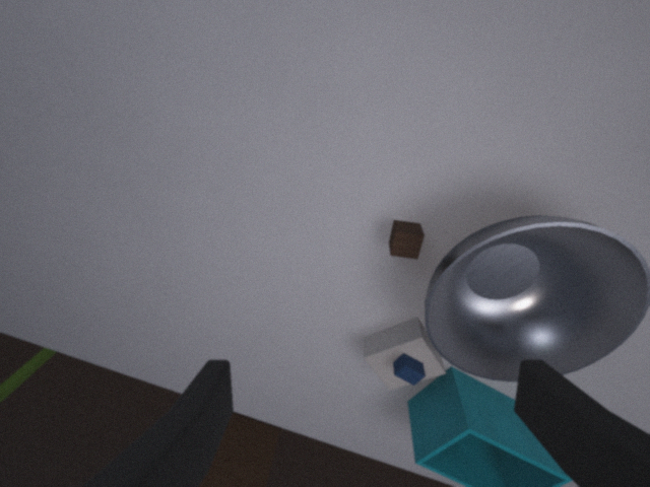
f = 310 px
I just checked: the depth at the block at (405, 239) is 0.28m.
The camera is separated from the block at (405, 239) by 0.28m.
